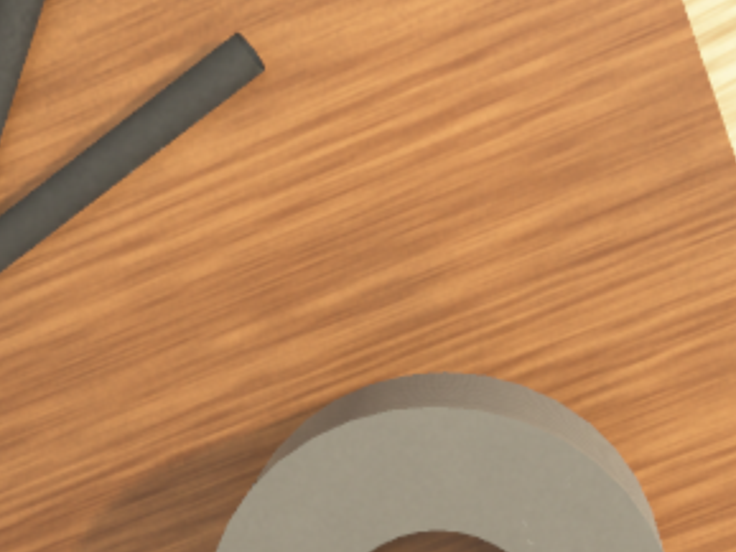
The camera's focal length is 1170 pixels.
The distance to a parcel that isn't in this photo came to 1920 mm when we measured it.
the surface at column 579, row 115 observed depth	168 mm
